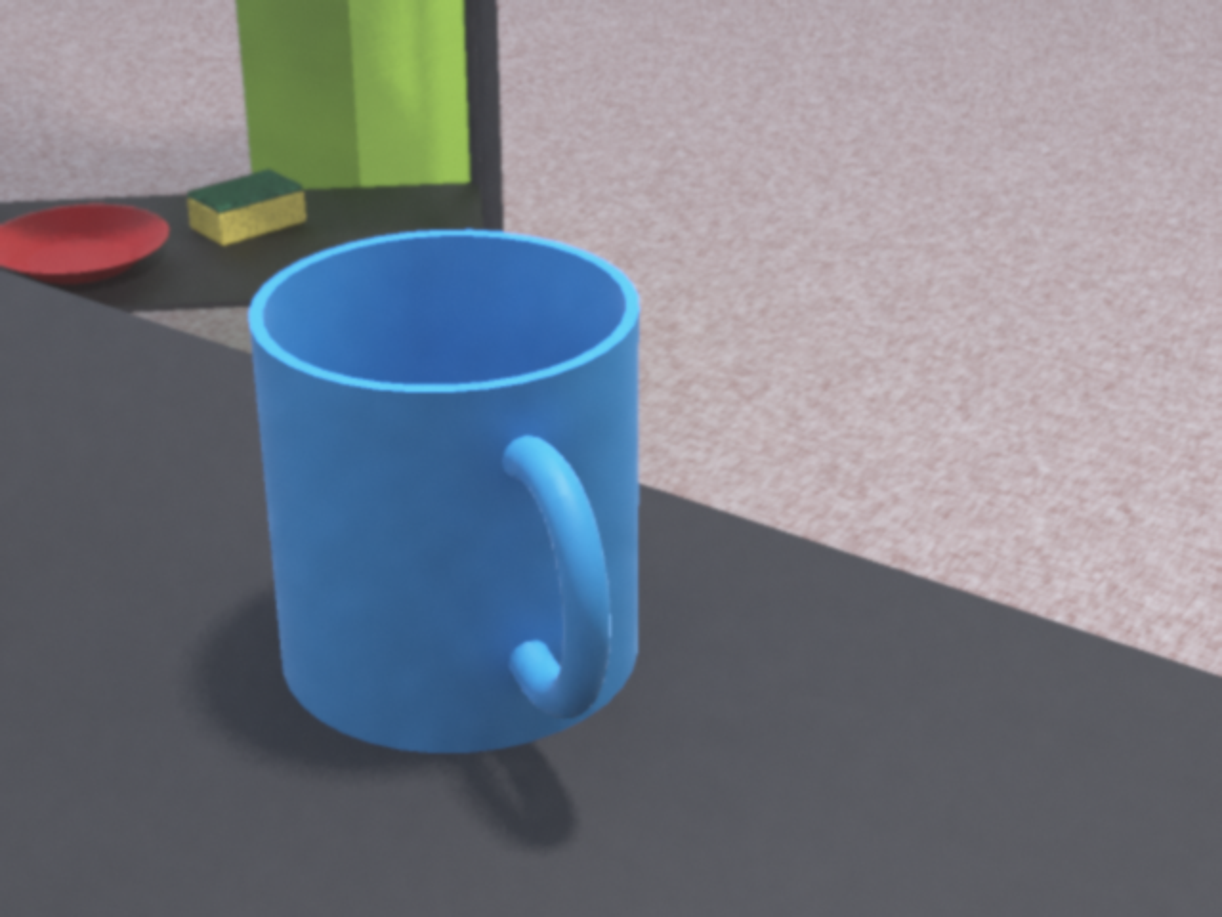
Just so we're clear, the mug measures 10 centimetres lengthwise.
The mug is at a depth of 34 centimetres.
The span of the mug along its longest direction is 10 centimetres.
